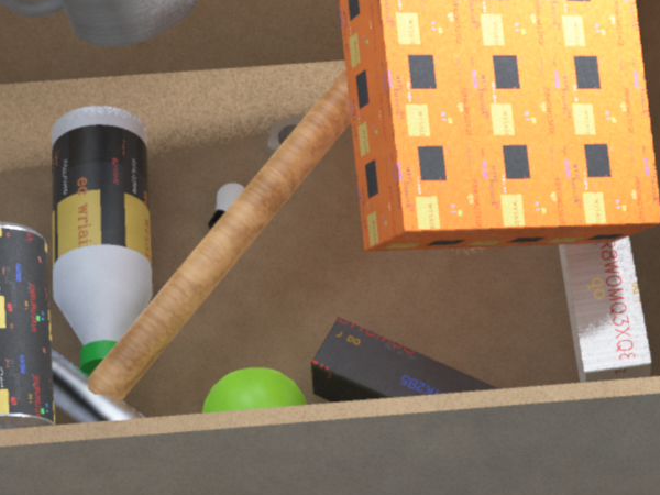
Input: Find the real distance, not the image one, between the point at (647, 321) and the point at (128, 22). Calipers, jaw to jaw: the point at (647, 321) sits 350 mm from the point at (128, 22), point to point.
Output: 350 mm
